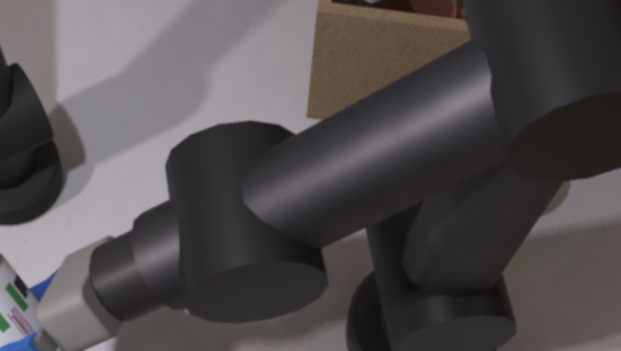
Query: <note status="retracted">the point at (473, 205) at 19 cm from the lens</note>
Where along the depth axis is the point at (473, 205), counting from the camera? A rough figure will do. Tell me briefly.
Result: Maybe 82 cm.
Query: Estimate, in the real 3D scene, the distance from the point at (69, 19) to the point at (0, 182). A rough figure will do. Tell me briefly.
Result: Close to 22 cm.
